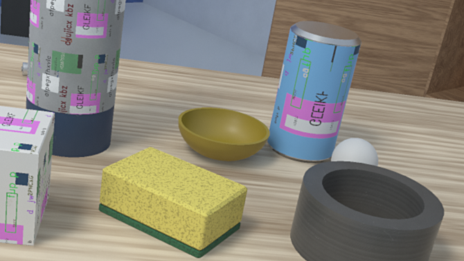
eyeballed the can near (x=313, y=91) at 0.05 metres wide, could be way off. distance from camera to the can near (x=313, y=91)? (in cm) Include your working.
Real size: about 6.4 cm
Edge pixels: (278, 83), (345, 100)
Size in the image = sqrt((345 - 278)^2 + (100 - 83)^2) = 69 px
Focal length: about 690 px
Distance = focal length * real size / size in the image = 690 * 6.4 / 69 = 64.0 cm
